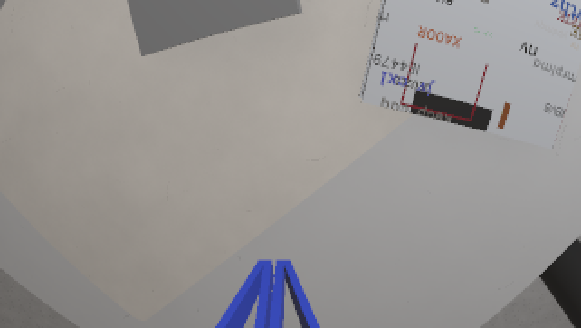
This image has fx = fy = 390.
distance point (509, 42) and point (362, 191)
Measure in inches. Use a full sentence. From point (509, 42) to point (362, 191) it is 6 inches.
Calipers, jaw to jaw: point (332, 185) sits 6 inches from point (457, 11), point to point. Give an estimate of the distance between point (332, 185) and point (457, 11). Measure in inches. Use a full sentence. The vector from point (332, 185) to point (457, 11) has a length of 6 inches.
